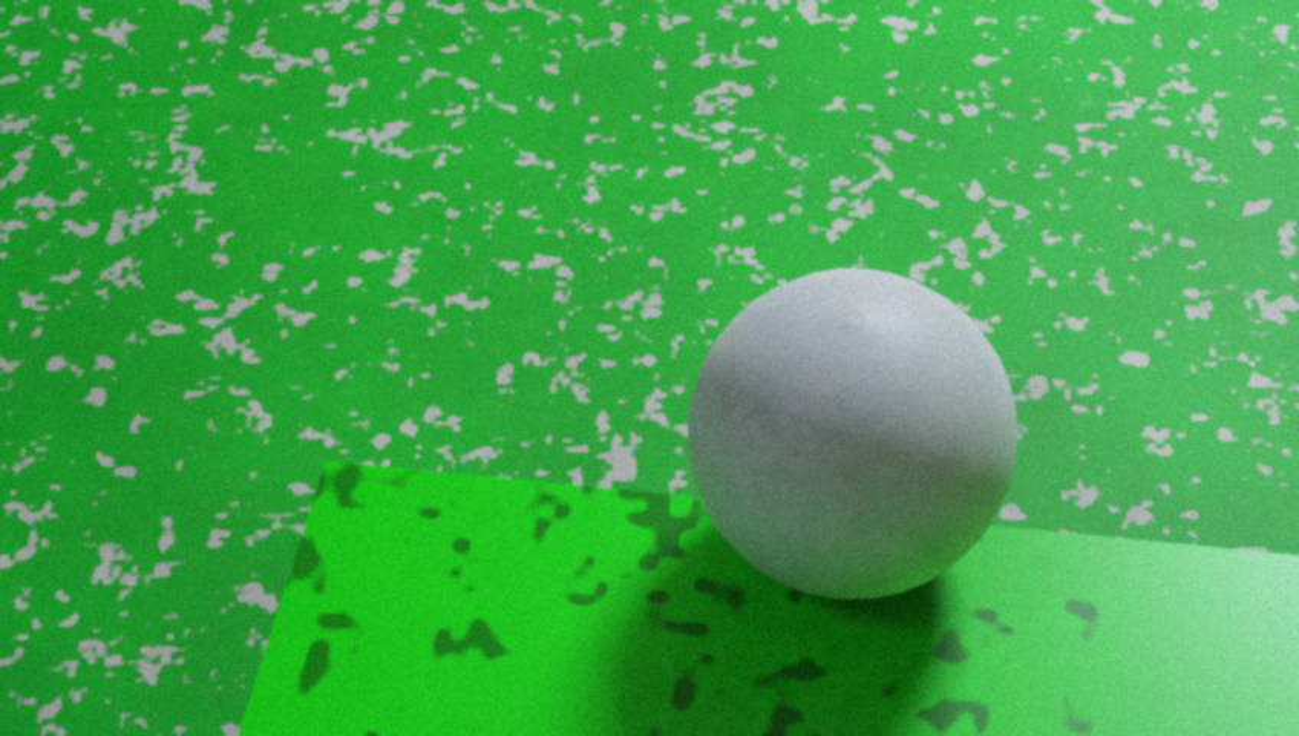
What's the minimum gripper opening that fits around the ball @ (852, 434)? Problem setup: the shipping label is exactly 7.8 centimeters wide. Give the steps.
Depth ~ 34.2 cm
Edge pixels: (688, 433), (1017, 433)
Span in pixels = 1017 - 688 = 329 px
Focal length ~ 2450 px
Physical span = depth * span in pixels / focal length = 34.2 * 329 / 2450 = 4.6 cm
